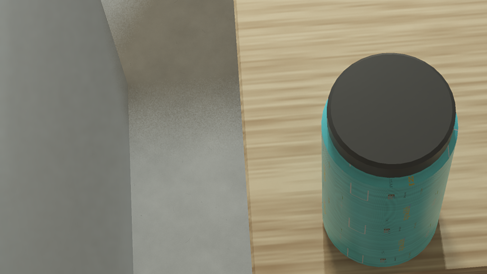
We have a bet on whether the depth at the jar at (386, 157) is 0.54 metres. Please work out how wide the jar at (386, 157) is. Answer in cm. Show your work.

Depth ≈ 66.3 cm
Opposite edges: (321, 159), (452, 159)
Apparent size = 452 − 321 = 131 px
Focal length ≈ 1270 px
True size = depth × apparent size ÷ focal length = 66.3 × 131 ÷ 1270 = 6.8 cm
